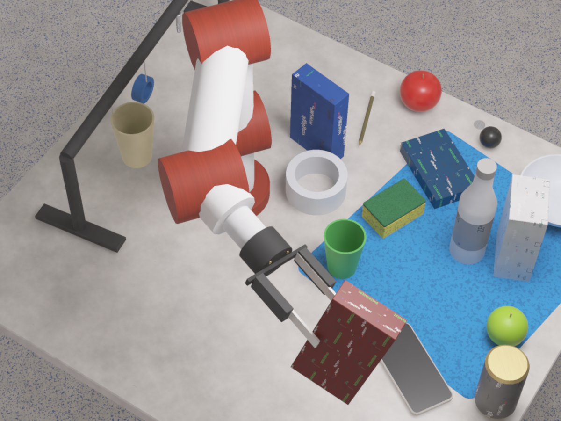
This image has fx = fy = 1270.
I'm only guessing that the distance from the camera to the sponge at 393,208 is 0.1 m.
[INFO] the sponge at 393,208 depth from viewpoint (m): 2.1
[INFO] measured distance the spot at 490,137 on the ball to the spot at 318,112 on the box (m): 0.3
